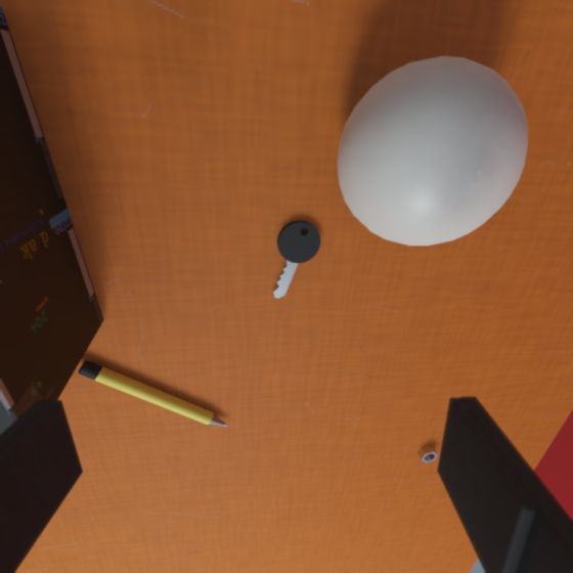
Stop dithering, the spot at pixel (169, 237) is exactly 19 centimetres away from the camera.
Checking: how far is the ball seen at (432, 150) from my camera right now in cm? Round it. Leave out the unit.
12
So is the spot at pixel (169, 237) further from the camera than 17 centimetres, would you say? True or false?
True.
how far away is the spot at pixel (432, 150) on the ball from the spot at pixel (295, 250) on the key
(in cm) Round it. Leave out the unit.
10
